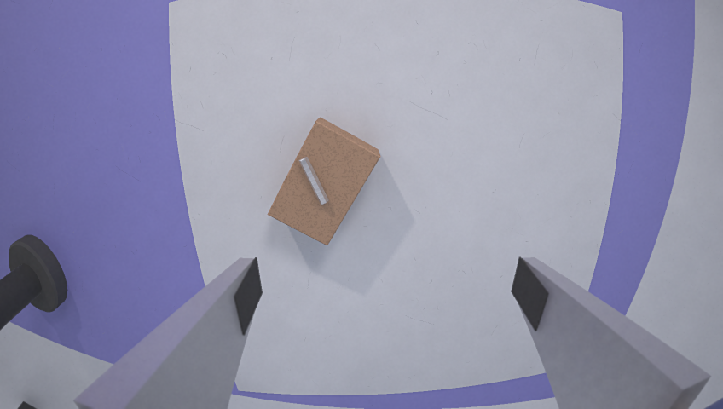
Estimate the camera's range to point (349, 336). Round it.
Around 29 centimetres.
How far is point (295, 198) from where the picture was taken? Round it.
Around 22 centimetres.
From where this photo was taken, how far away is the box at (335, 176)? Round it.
Around 22 centimetres.
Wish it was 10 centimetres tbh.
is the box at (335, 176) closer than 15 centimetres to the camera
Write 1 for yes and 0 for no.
0
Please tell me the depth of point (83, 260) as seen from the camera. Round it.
Around 27 centimetres.
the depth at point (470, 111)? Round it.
Around 23 centimetres.
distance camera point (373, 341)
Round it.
Around 30 centimetres.
